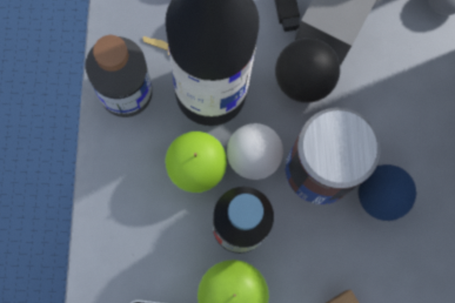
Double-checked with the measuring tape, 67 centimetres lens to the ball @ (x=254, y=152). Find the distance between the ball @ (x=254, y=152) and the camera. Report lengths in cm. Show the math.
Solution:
Depth ~ 67.0 cm, as given
Answer: 67.0 cm
